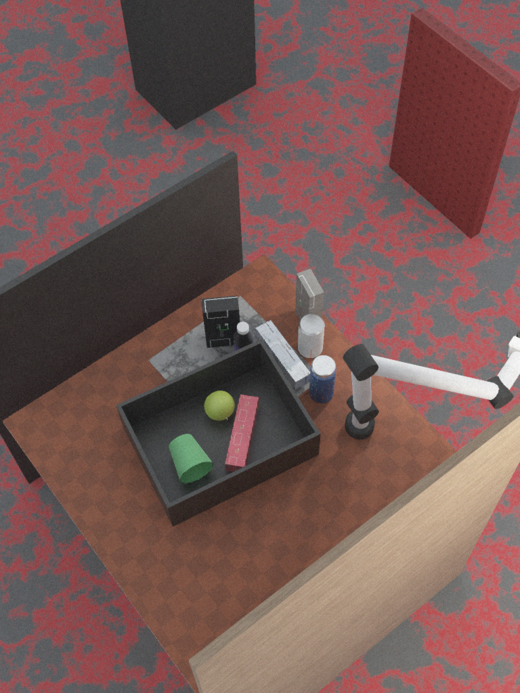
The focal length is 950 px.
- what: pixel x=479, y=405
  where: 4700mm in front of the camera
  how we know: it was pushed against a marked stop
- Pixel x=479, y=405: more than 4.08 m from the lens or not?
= Yes.
